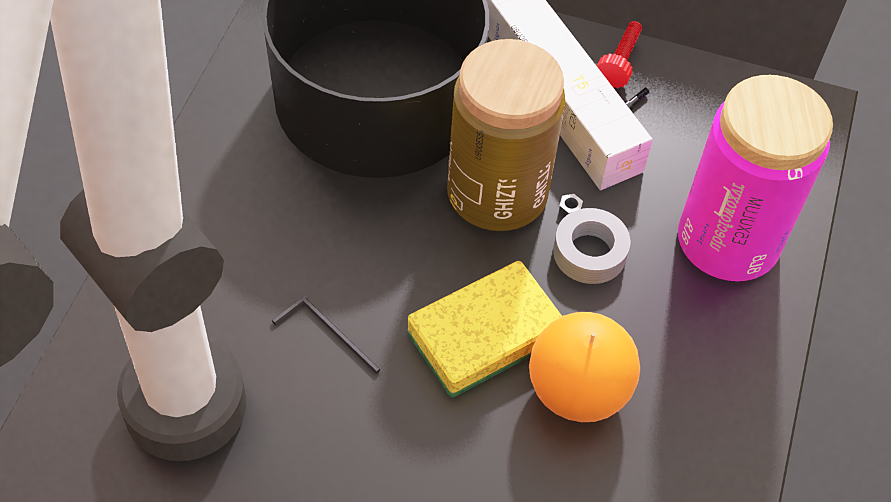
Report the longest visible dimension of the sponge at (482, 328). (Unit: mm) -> 99 mm
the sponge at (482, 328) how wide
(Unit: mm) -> 65 mm
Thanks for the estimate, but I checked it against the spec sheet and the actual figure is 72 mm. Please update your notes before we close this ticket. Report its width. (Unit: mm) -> 72 mm
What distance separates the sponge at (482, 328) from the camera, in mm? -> 1000 mm
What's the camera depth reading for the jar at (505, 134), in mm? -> 973 mm
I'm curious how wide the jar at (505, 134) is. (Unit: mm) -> 83 mm
